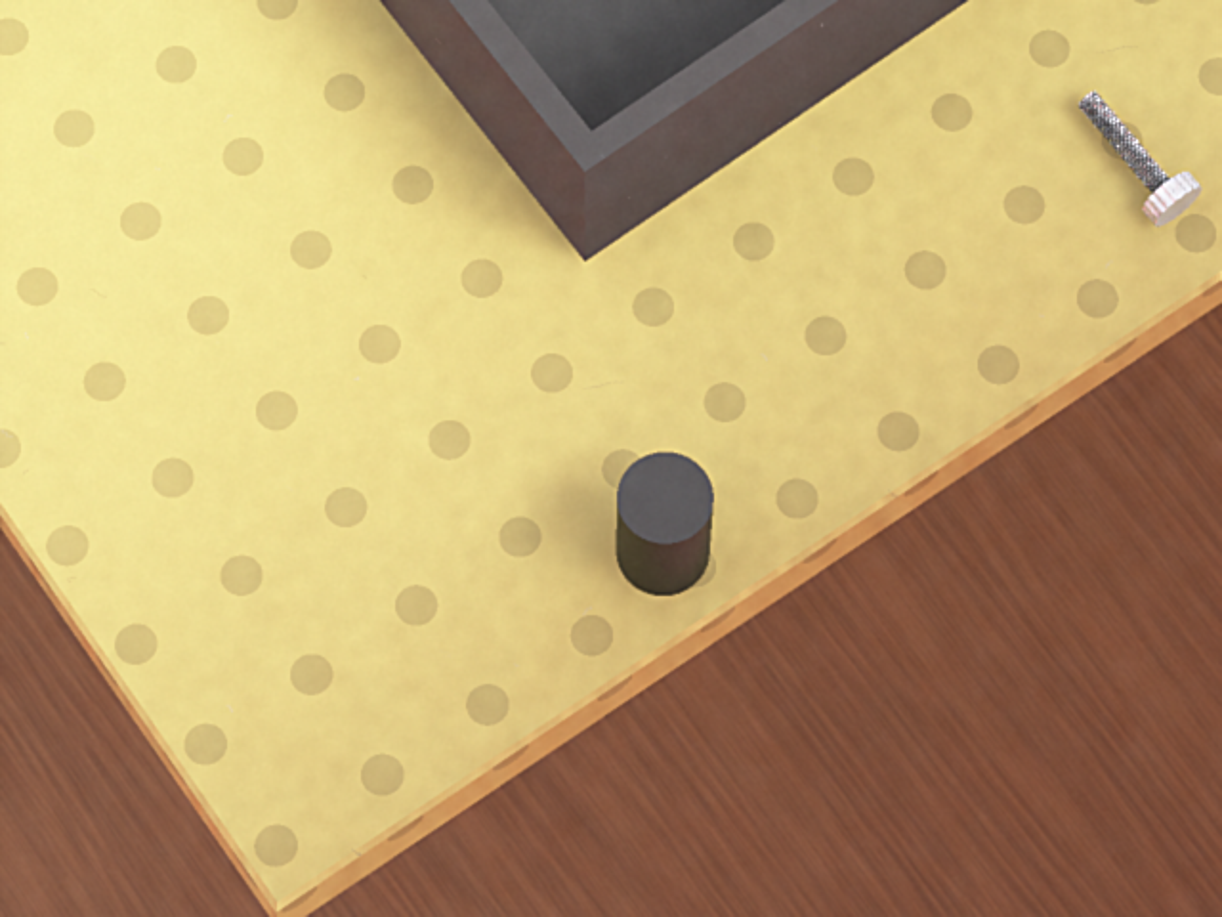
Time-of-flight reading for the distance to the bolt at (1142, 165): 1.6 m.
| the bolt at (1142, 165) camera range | 1.6 m |
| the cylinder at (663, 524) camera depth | 1.51 m |
